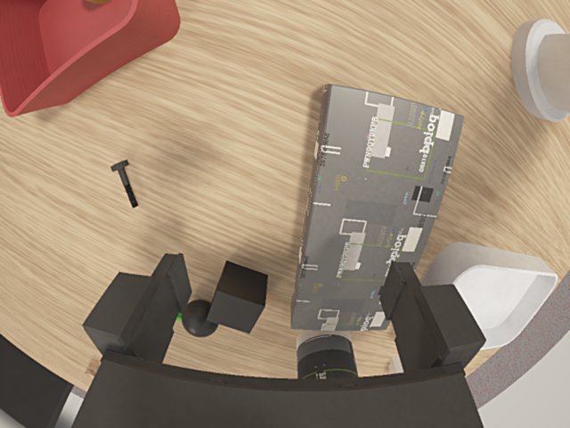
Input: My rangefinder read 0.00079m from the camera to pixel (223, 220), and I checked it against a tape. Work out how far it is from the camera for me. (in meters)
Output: It looks closer to 0.198m, so I'd double-check that 0.00079m.
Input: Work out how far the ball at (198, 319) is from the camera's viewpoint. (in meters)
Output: 0.207m
